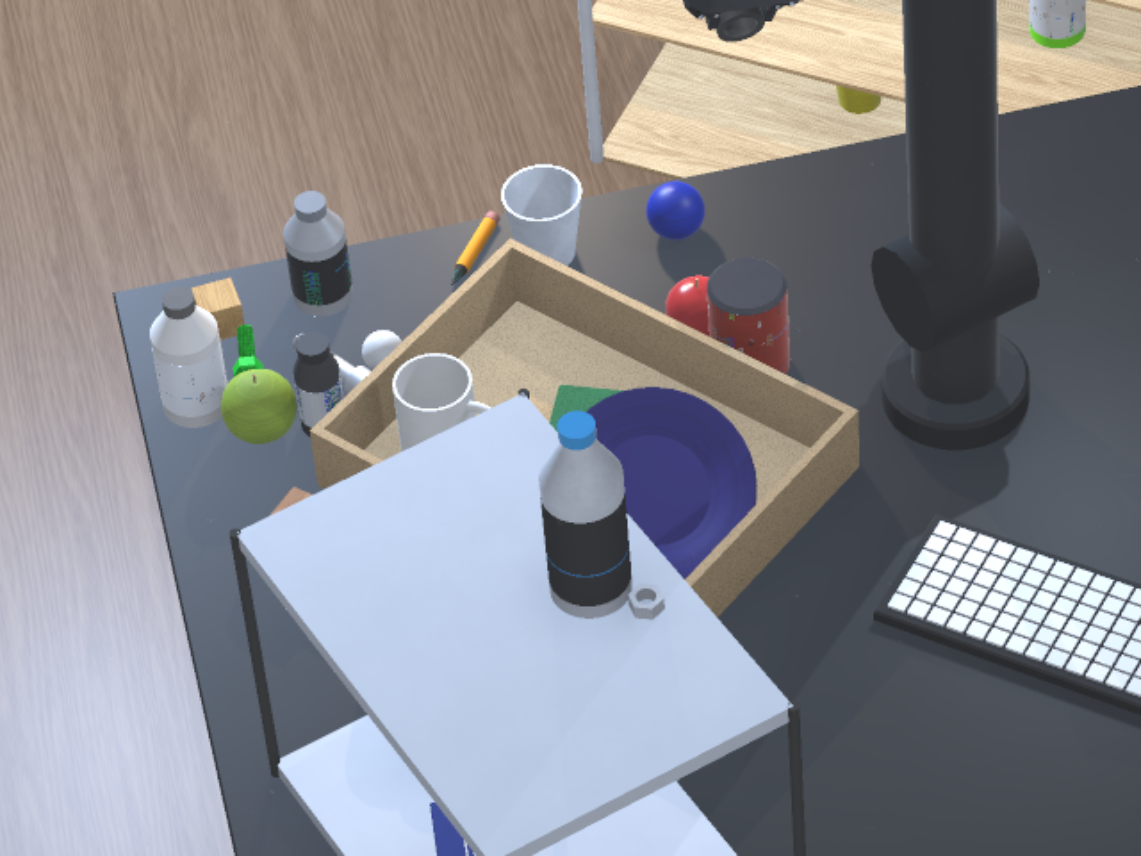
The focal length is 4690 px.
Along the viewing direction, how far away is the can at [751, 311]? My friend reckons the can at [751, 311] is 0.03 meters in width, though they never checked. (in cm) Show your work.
Real size ≈ 7.2 cm
Endpoints: (707, 318), (786, 315)
Size in the image = sqrt((786 - 707)^2 + (318 - 315)^2) = 79 px
Depth = focal length * real size / size in the image = 4690 * 7.2 / 79 = 427.4 cm
